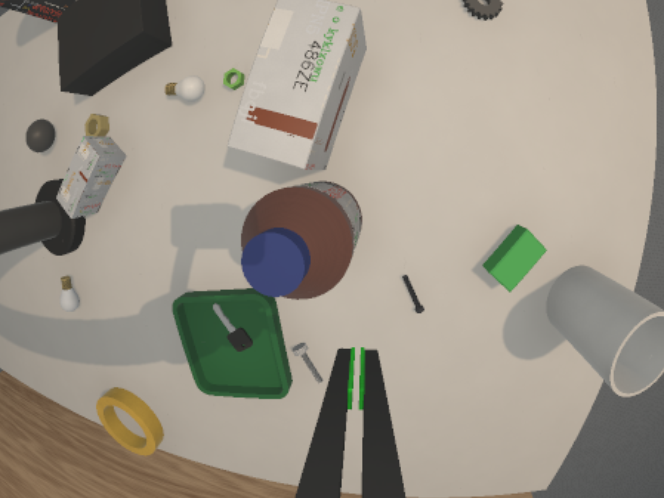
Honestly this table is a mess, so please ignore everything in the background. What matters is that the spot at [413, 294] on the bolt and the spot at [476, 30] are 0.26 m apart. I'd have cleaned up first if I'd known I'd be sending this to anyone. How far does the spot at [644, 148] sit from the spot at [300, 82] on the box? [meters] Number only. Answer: 0.354
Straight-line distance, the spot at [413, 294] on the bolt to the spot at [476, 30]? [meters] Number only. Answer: 0.26
